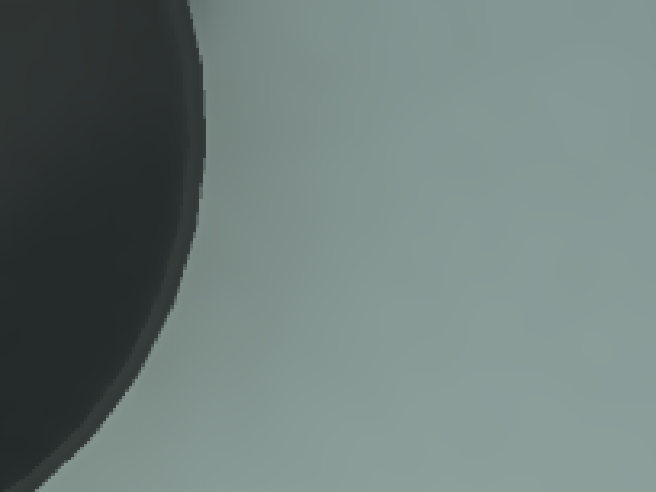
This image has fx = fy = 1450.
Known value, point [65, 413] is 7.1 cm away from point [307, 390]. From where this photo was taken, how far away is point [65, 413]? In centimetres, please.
36.8 cm
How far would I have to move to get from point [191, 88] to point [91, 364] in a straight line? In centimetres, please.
8 cm
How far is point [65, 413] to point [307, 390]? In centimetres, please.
7.1 cm
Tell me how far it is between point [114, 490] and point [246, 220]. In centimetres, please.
8.6 cm
